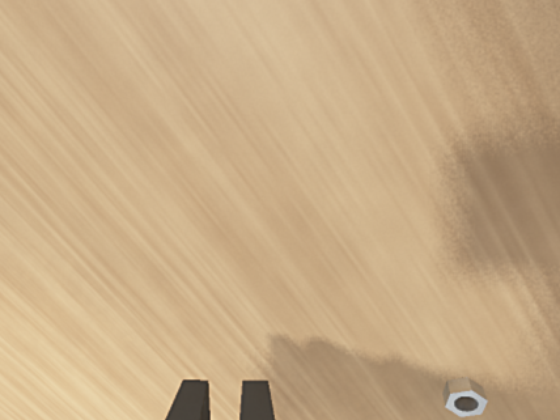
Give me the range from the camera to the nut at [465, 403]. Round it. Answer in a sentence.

The nut at [465, 403] has a depth from the camera of 14cm.

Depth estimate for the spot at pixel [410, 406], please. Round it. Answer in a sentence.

Seen from the camera, the spot at pixel [410, 406] lies at a depth of 15cm.

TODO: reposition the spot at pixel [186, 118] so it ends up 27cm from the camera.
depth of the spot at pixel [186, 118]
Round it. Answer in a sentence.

The spot at pixel [186, 118] sits 12cm from the camera.

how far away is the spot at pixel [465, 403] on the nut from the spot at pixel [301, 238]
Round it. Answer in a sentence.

The vector from the spot at pixel [465, 403] on the nut to the spot at pixel [301, 238] has a length of 9cm.

